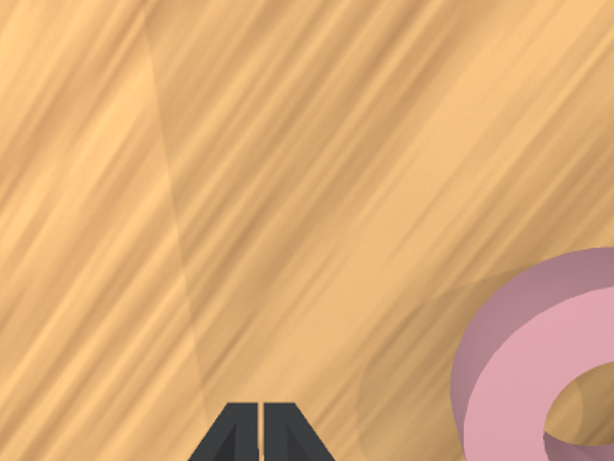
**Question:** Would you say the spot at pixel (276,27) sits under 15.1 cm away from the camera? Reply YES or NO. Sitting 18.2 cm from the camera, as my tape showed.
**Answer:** NO

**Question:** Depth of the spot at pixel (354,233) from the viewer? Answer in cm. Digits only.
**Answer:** 19.7

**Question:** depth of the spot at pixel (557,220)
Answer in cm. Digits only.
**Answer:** 19.6

